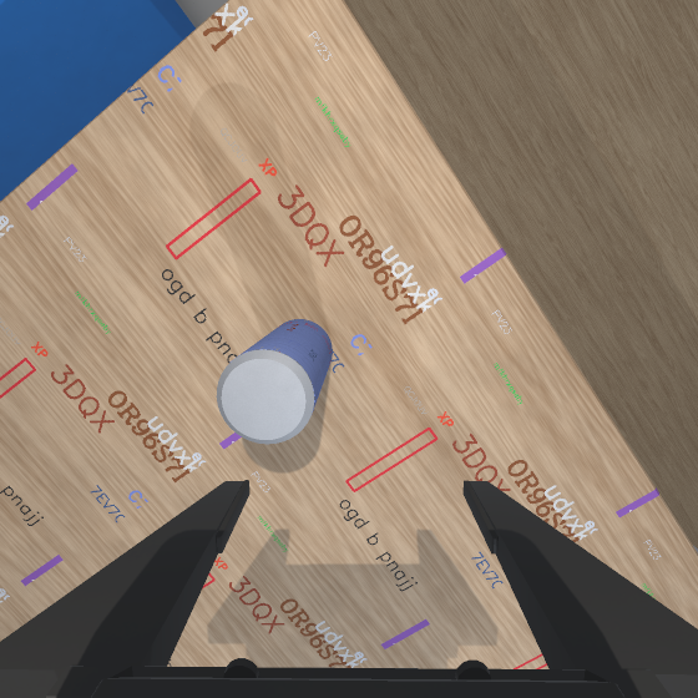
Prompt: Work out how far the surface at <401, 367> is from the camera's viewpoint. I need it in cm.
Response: 36.1cm

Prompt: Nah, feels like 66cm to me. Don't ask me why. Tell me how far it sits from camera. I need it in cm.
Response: 36.1cm

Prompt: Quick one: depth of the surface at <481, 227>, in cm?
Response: 33.7cm

